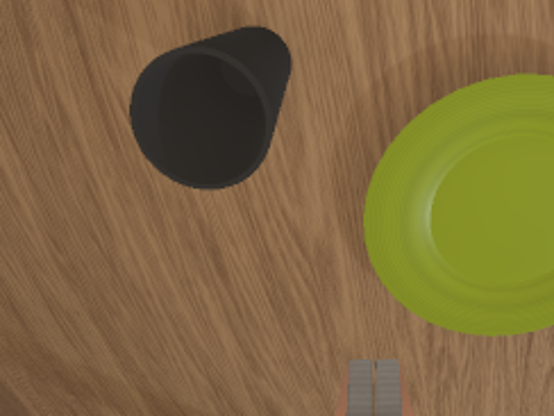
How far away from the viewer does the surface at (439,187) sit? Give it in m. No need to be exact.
0.32
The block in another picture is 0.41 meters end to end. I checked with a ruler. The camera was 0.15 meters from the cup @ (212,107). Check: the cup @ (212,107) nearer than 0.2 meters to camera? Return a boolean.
true
